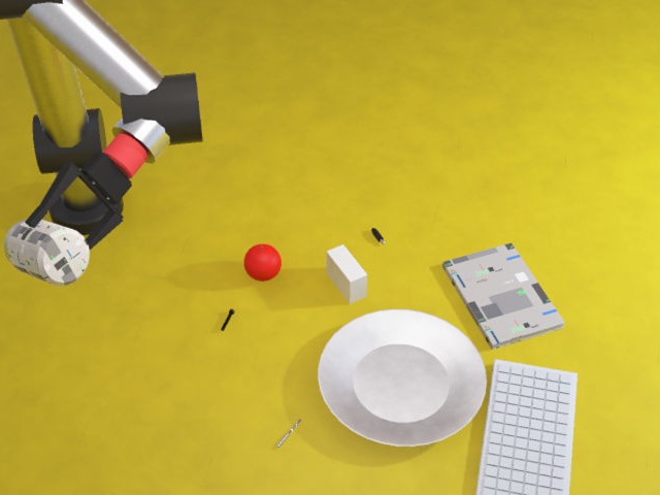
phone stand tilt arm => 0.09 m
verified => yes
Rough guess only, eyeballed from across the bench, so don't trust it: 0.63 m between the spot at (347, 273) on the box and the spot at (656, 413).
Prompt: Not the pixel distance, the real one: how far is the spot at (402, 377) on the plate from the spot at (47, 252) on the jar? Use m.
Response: About 0.6 m

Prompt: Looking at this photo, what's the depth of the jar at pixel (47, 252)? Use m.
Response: About 1.39 m

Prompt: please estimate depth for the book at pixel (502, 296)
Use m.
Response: About 1.76 m

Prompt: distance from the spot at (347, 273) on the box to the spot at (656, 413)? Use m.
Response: About 0.53 m

